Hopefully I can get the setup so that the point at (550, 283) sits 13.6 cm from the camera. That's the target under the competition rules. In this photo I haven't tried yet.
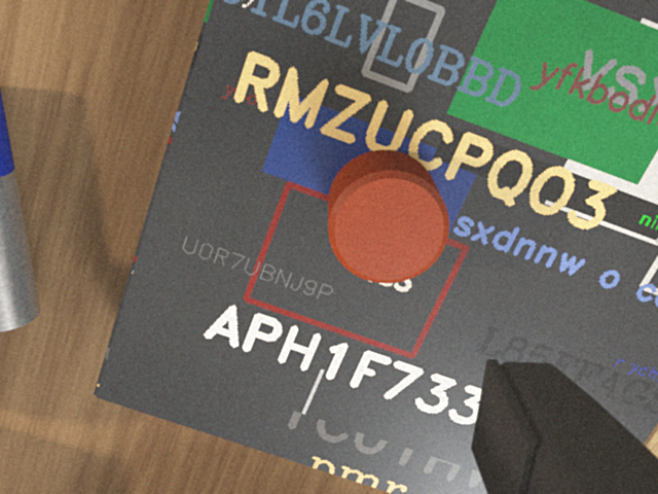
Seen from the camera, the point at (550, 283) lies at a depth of 18.2 cm.
